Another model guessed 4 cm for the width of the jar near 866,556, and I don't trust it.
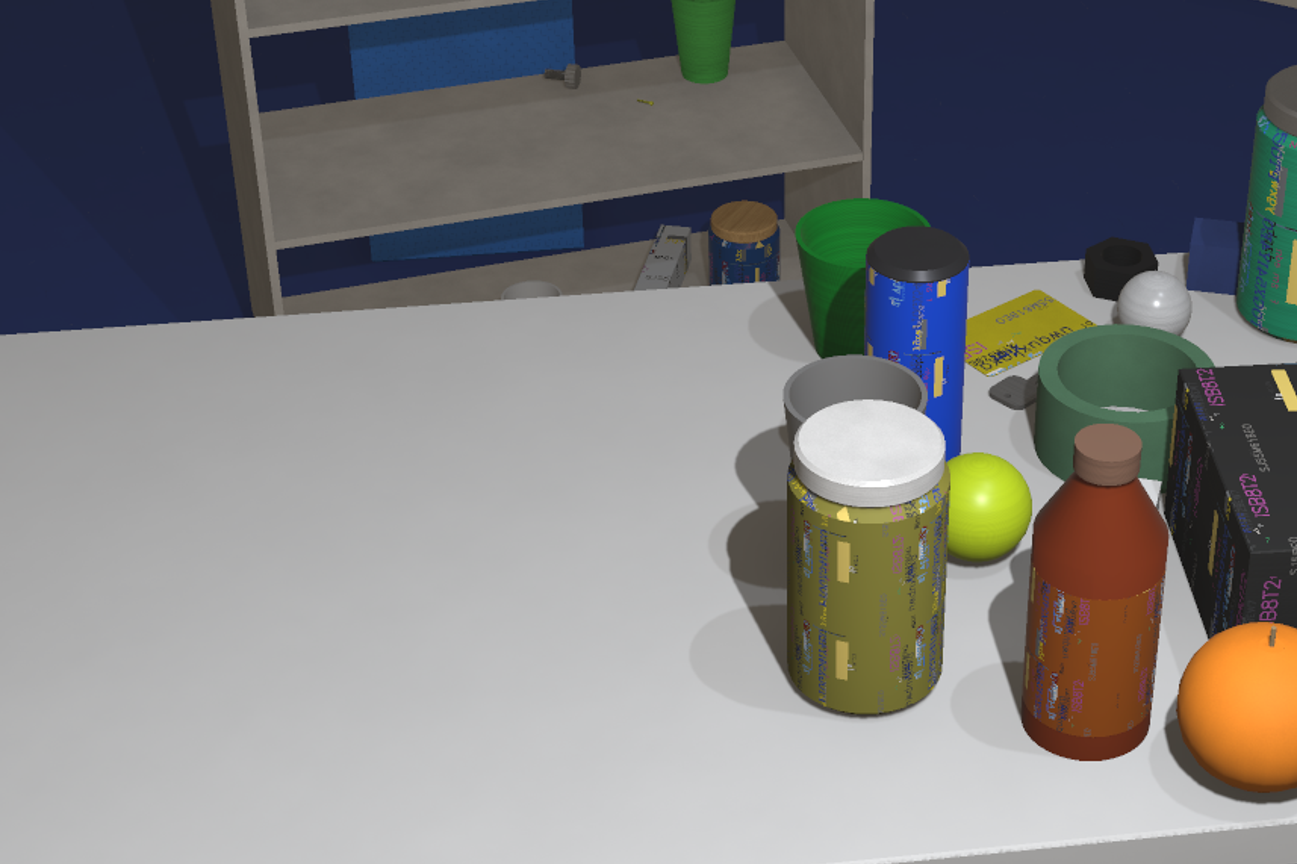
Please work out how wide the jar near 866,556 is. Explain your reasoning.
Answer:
Distance from the camera ≈ 126.2 cm
Endpoints: (787, 557), (946, 557)
Apparent size = 946 − 787 = 159 px
Focal length ≈ 2720 px
Actual size = distance from the camera × apparent size ÷ focal length = 126.2 × 159 ÷ 2720 = 7.4 cm
